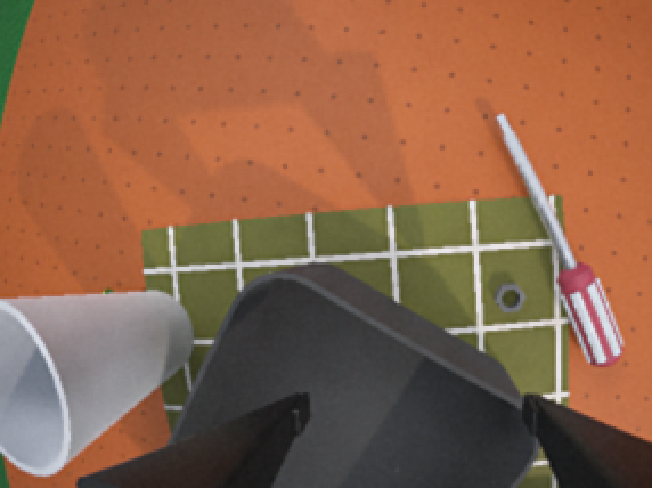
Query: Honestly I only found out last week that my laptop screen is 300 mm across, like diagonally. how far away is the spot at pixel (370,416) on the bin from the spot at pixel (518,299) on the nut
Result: It comes to 94 mm.
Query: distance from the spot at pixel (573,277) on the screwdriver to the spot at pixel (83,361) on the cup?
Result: Estimated: 203 mm.
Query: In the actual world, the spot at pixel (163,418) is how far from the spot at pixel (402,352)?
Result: My estimate is 151 mm.
